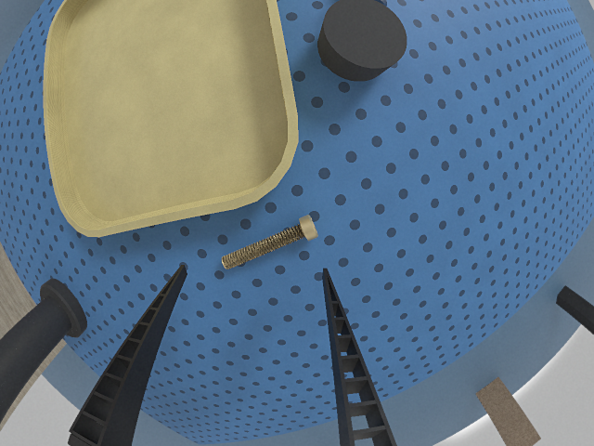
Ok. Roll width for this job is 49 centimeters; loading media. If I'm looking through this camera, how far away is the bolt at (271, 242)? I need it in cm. 17.9 cm
